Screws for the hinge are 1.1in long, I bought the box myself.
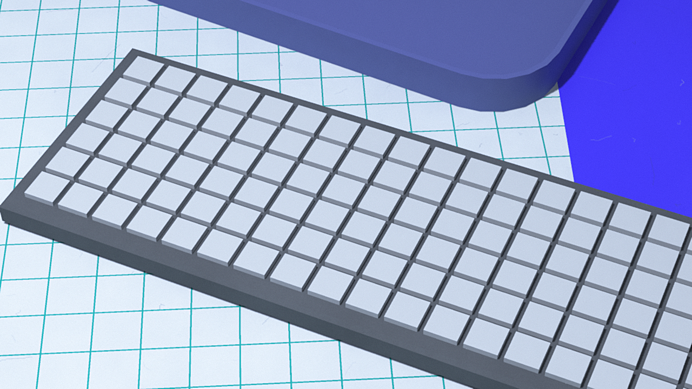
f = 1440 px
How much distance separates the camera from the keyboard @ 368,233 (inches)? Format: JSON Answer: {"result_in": 26.9}
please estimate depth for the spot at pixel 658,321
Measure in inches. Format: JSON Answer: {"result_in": 25.6}
